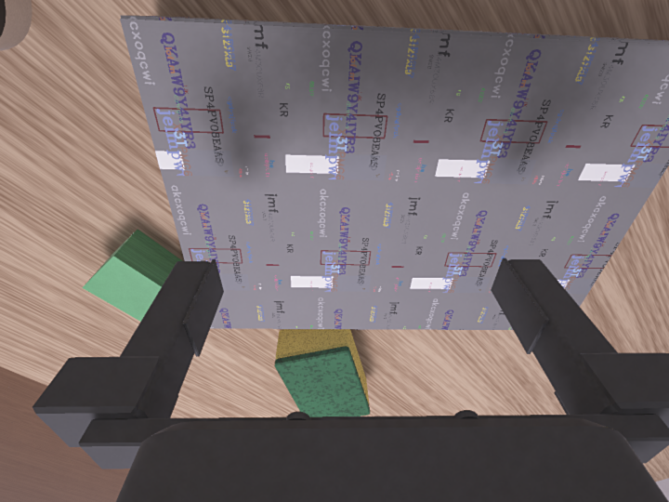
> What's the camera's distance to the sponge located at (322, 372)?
0.245 m.
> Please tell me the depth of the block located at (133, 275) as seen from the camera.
0.196 m.
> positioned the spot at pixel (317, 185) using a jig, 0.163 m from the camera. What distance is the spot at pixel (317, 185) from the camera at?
0.163 m.
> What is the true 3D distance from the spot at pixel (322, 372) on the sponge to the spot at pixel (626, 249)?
0.231 m.
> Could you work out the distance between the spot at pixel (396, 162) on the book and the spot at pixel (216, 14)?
0.105 m.
